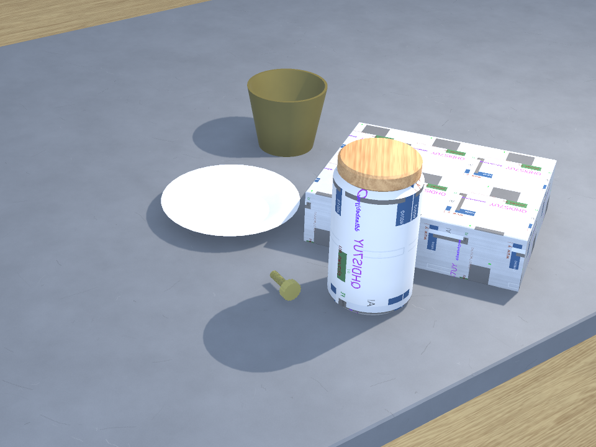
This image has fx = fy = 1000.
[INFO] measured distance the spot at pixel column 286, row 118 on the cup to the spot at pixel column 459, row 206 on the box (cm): 25
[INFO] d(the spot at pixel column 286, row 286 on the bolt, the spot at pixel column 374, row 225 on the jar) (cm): 11
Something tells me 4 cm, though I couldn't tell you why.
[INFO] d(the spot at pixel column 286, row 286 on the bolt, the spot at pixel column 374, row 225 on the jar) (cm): 11
